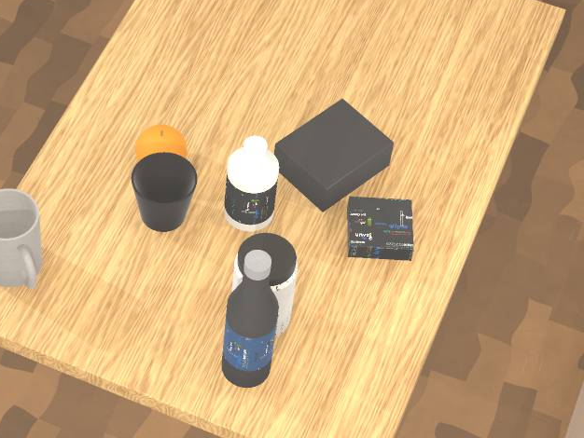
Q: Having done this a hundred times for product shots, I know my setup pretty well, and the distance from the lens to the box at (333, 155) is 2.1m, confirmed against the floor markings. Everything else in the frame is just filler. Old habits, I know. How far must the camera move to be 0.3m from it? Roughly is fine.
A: Going by the figure you gave, it's 1.8m.
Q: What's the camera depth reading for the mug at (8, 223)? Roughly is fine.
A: The range from the camera to the mug at (8, 223) is 2.1m.
